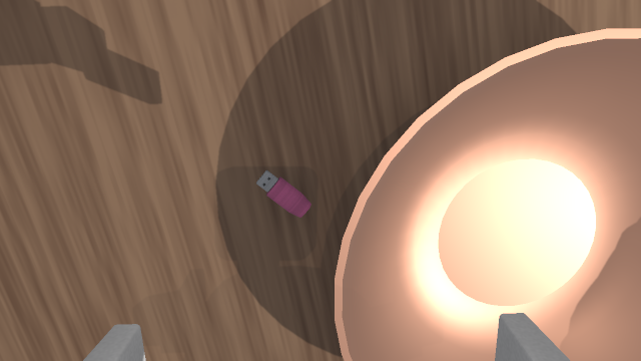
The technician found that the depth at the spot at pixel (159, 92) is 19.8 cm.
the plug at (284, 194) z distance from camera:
20.5 cm
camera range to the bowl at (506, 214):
21.7 cm
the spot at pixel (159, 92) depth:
19.8 cm
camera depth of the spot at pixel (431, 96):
20.3 cm
